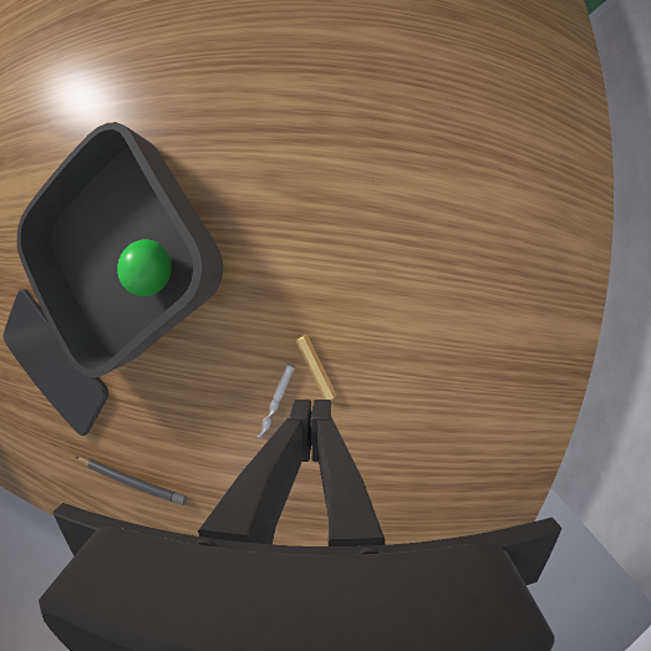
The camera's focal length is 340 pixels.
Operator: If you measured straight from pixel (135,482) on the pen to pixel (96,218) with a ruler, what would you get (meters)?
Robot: 0.237 m.
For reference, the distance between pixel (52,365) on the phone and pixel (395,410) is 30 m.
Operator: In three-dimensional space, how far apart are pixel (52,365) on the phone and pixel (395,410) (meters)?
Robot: Roughly 0.309 m. The 30 m figure must have the wrong number or unit.
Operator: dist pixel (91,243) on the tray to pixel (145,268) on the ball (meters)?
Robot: 0.09 m.
